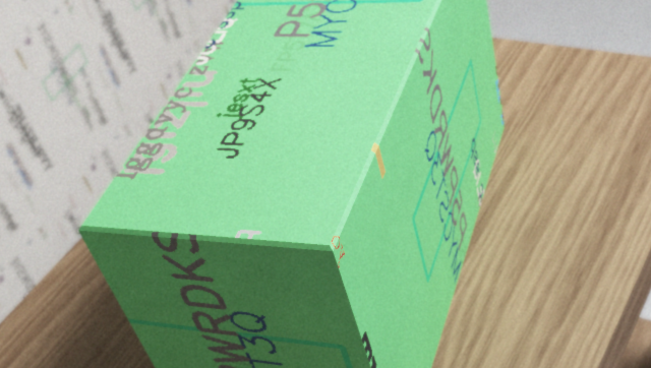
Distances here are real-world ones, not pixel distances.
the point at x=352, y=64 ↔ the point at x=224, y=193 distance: 0.048 m
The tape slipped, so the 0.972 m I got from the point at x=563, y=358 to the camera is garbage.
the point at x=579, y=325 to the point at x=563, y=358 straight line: 0.011 m
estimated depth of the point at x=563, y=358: 0.244 m
